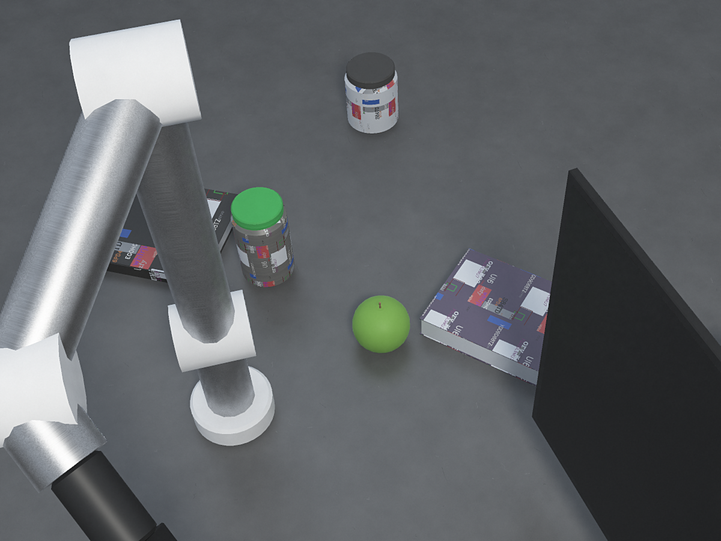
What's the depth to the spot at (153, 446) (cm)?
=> 121.7 centimetres
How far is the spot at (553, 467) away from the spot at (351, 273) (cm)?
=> 39.2 centimetres
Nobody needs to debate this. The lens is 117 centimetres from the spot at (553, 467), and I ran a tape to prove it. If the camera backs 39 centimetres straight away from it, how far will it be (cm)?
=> 156 centimetres
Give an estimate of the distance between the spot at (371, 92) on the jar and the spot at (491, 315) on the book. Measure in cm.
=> 42 centimetres
